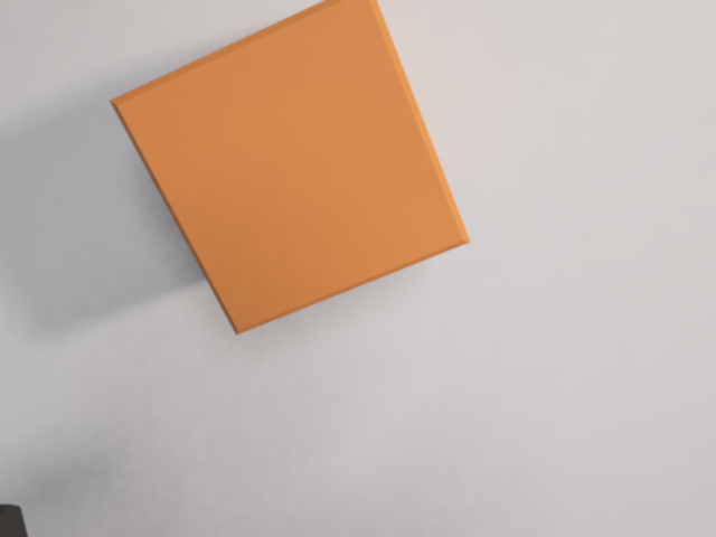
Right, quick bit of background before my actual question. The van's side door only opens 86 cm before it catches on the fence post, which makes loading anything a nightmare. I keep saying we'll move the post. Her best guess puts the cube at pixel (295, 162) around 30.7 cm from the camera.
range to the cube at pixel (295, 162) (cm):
12.3
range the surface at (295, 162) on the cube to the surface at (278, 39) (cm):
2.2
